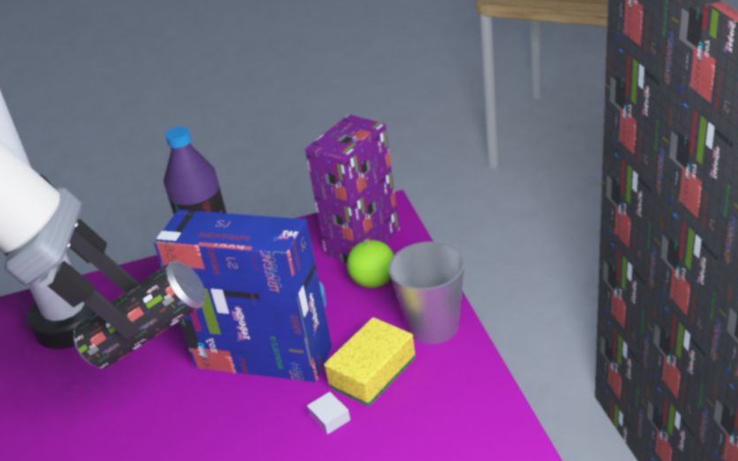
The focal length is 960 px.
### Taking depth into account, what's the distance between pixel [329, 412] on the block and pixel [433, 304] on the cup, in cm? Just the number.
17.4

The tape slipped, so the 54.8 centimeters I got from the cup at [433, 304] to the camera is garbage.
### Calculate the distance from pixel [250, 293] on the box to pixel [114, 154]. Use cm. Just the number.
190.4

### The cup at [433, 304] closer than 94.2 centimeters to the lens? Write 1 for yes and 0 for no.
0

